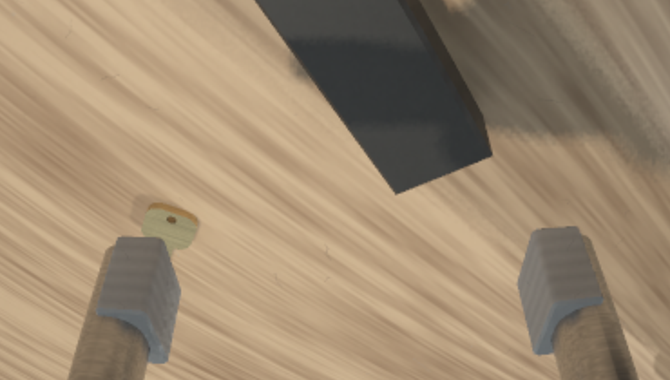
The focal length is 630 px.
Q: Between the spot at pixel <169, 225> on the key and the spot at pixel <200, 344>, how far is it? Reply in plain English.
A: 9.1 centimeters
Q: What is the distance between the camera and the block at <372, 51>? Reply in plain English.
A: The depth is 15.4 centimeters.
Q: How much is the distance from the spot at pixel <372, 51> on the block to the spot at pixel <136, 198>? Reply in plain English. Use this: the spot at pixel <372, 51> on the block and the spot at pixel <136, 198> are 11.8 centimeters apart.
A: That's given as 11.8 centimeters.
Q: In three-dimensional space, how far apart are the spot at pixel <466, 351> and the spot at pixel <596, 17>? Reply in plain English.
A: Straight line: 18.2 centimeters.
